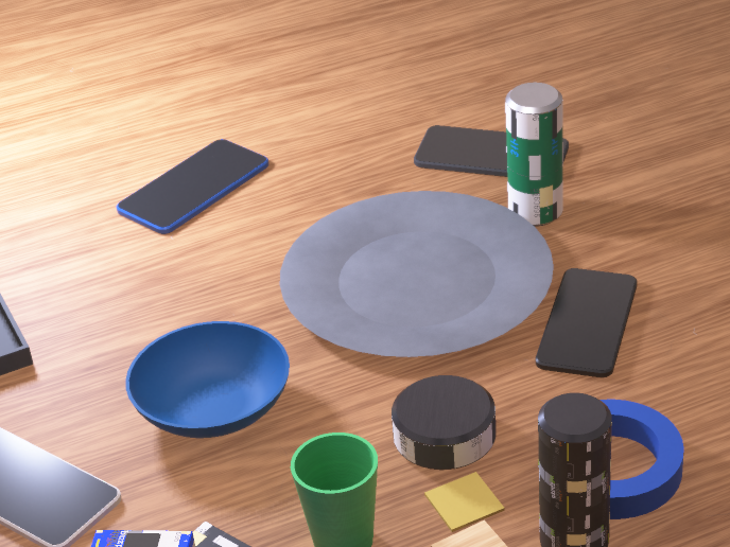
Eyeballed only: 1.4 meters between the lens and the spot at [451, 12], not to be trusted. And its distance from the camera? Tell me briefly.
The z-distance from the camera to the spot at [451, 12] is 1.95 meters.
